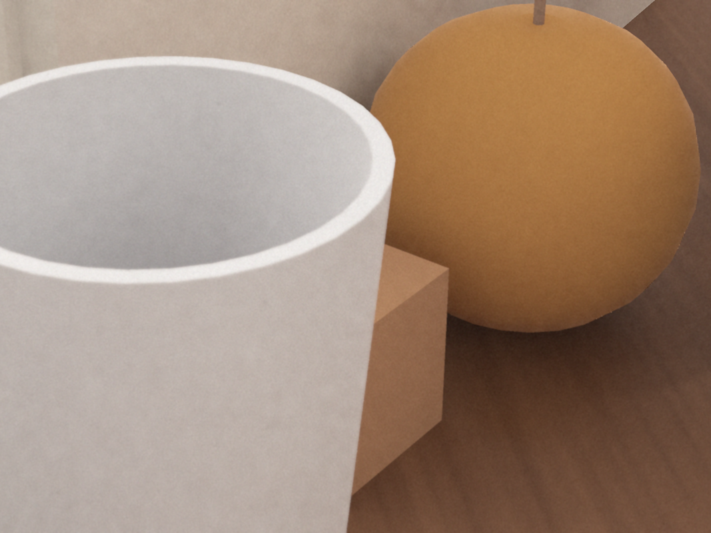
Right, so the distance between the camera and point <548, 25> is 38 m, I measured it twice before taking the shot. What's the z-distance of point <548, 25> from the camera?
I think there's been a mix-up: it looks like 38 cm, not 38 m.
